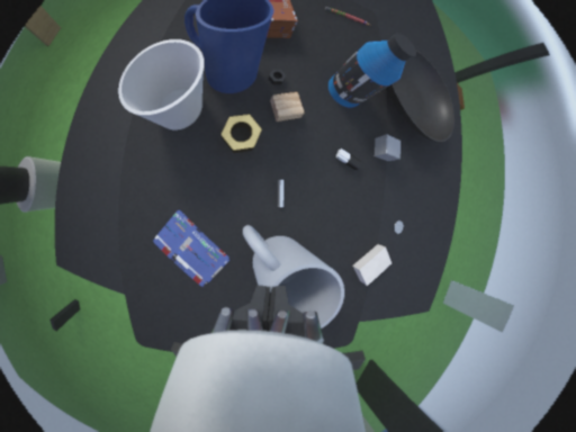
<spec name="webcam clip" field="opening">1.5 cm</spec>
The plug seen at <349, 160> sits 25 cm from the camera.
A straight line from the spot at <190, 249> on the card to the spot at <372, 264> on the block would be 25 cm long.
